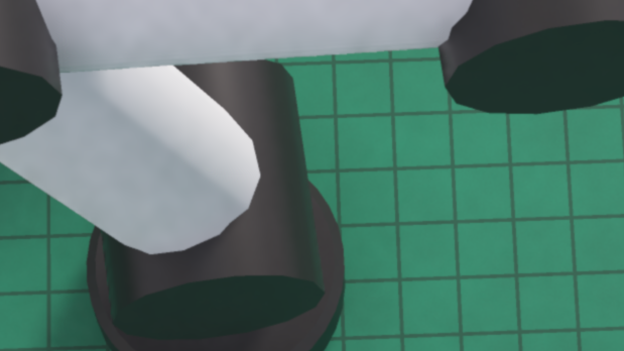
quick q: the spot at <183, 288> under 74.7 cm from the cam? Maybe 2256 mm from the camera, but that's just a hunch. no
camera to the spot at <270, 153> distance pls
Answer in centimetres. 109.1
